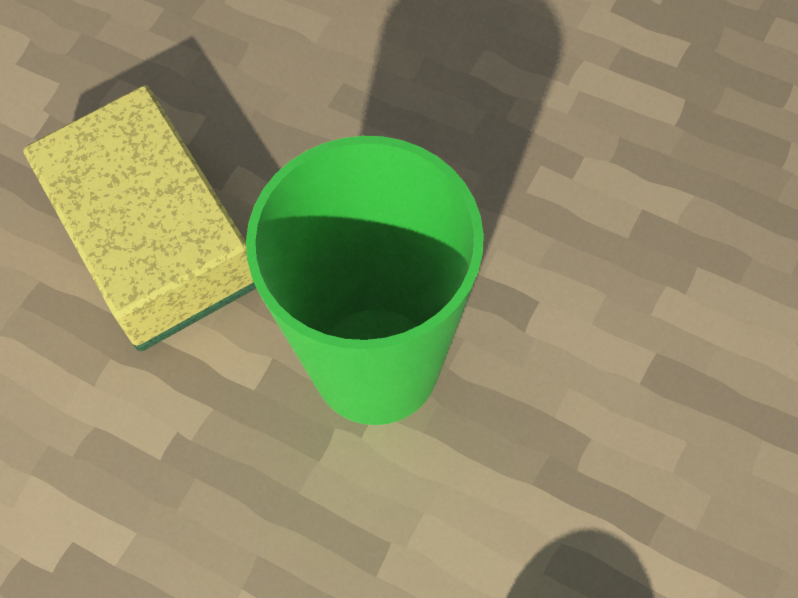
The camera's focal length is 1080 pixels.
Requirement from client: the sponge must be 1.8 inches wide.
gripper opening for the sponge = 2.3 inches
